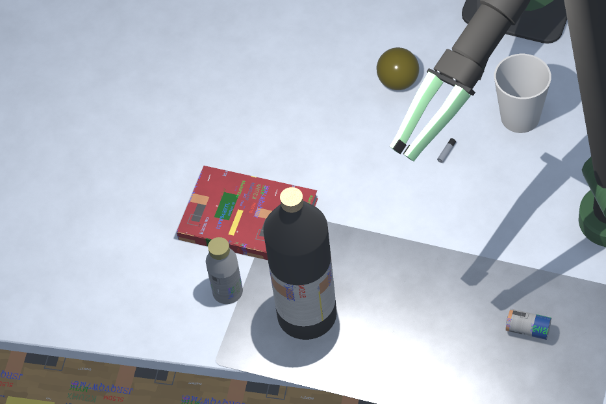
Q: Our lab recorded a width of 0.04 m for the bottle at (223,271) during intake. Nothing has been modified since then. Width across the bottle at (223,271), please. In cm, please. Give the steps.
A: True size ~ 4.0 cm (your figure)
Answer: 4.0 cm
